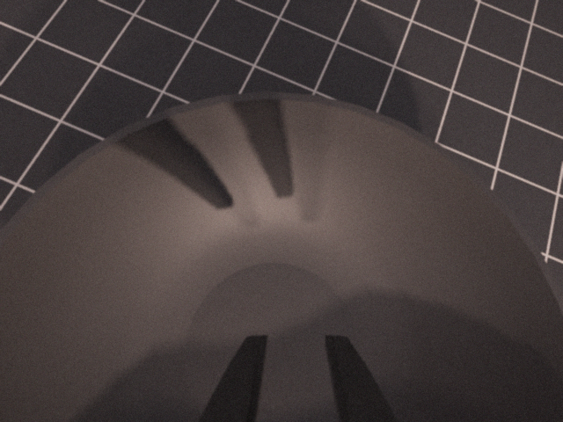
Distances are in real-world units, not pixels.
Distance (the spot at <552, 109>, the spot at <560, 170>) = 3.9 cm
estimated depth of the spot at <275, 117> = 11.8 cm
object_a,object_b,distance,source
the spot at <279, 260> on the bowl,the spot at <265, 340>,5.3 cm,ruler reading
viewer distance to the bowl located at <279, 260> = 15.1 cm
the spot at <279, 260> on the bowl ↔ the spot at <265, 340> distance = 5.3 cm
